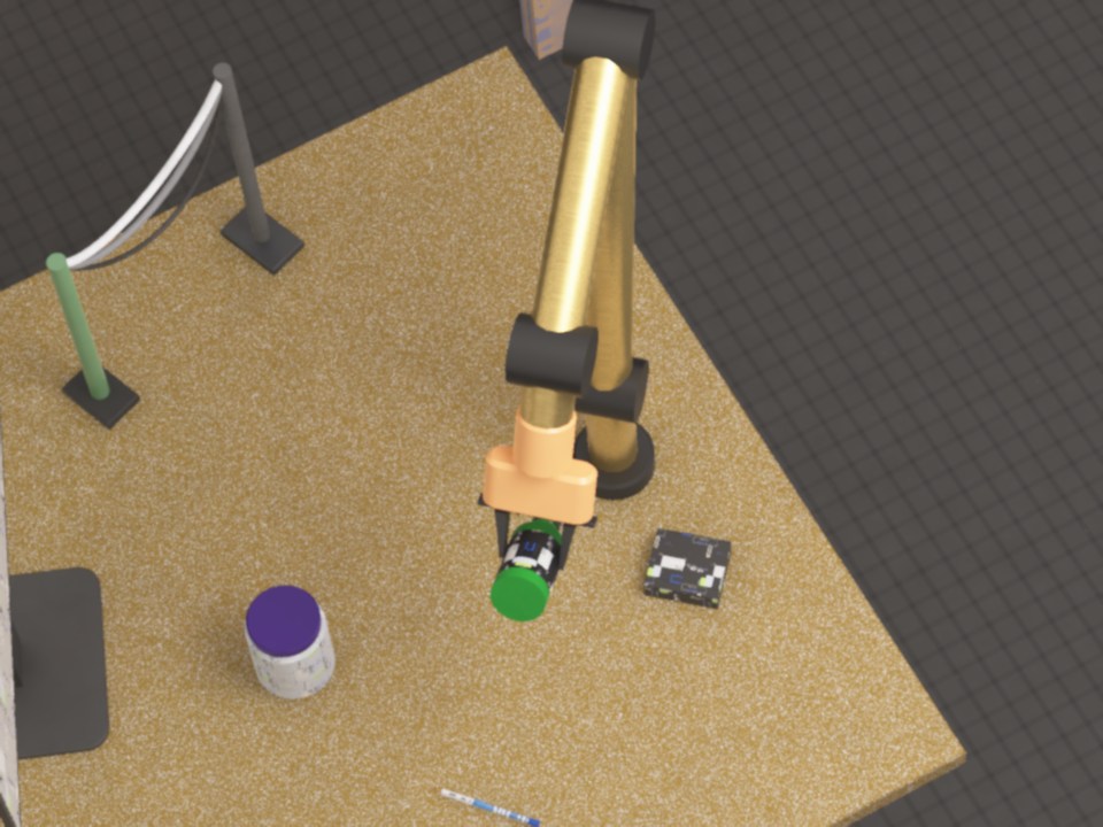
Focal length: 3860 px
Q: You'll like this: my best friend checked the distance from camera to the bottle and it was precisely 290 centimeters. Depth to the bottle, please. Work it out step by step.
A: Depth ≈ 290.0 cm (from the question)
So the depth is 290.0 cm.
